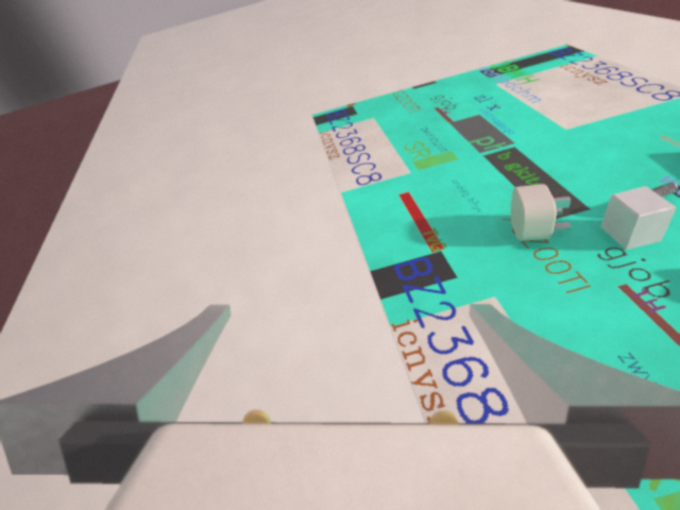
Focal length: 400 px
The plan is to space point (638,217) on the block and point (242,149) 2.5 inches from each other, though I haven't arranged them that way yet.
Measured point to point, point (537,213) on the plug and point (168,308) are 13 inches apart.
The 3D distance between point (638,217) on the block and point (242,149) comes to 19.2 inches.
